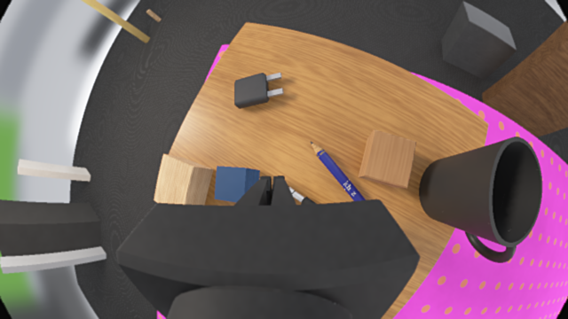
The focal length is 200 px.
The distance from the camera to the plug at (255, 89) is 21.5cm.
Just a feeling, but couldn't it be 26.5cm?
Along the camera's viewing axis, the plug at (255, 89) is 21.5cm out.
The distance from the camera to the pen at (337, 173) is 18.5cm.
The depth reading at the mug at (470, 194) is 8.1cm.
